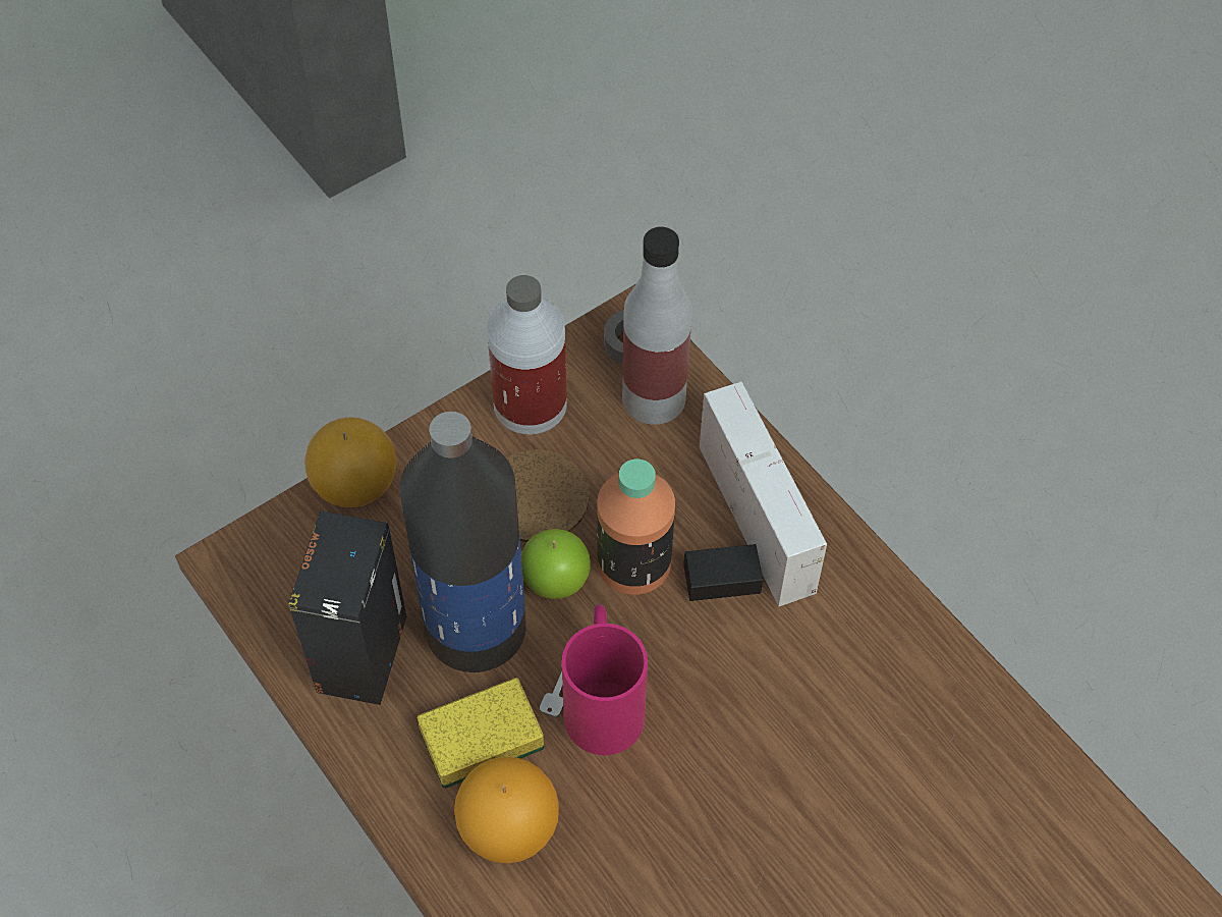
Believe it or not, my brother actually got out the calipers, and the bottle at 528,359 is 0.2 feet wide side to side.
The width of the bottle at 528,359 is 0.2 feet.
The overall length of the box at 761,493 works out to 0.6 feet.
